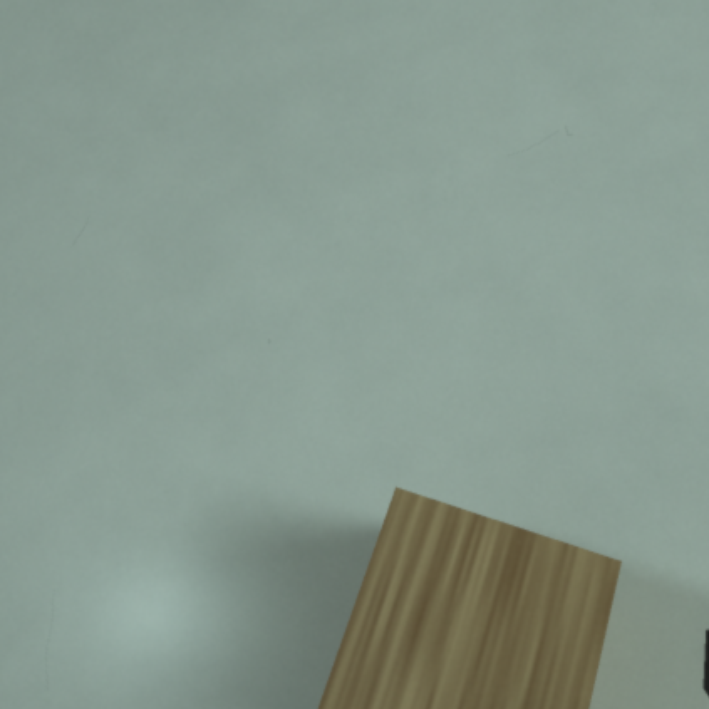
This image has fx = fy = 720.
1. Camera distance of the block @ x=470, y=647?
185 millimetres
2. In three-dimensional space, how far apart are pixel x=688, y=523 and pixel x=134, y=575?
199 millimetres
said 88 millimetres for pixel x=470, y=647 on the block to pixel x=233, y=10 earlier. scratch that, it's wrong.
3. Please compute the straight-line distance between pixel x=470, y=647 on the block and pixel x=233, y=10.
352 millimetres
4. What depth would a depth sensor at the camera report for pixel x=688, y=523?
241 millimetres
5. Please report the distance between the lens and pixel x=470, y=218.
307 millimetres
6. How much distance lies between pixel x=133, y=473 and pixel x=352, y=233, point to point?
135 millimetres
